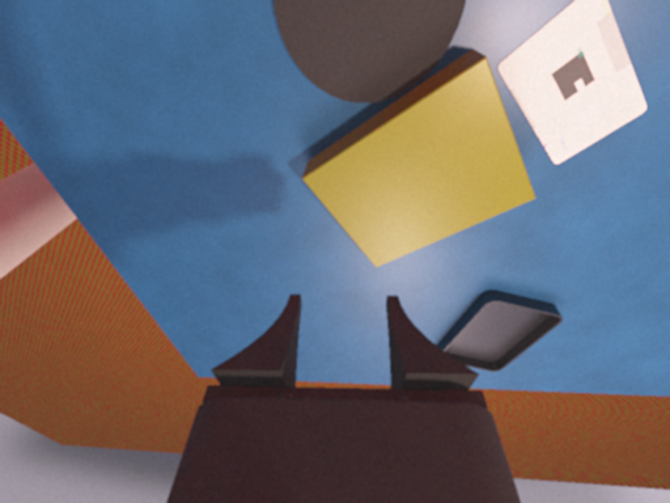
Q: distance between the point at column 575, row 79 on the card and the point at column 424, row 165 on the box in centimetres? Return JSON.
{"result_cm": 9.9}

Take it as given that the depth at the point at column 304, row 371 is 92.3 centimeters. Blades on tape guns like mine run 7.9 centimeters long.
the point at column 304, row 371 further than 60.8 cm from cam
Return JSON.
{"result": true}

